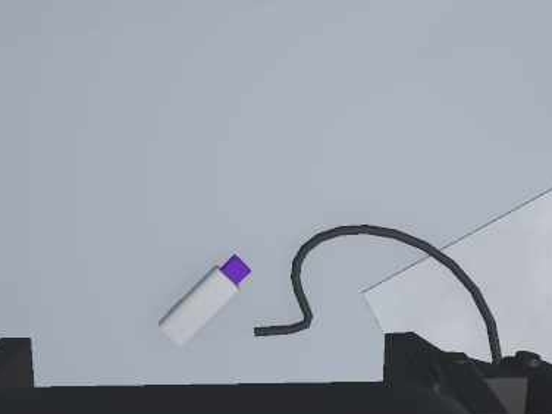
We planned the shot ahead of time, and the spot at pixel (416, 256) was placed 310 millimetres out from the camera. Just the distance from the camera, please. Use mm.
The depth of the spot at pixel (416, 256) is 310 millimetres.
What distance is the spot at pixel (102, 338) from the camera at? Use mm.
The distance from the camera to the spot at pixel (102, 338) is 285 millimetres.
